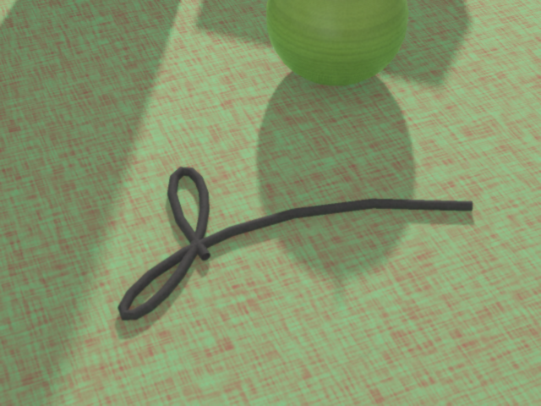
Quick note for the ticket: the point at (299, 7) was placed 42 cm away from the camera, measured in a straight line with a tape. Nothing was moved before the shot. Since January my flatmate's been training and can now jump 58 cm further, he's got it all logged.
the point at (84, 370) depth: 34 cm
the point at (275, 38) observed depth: 44 cm
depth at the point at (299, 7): 42 cm
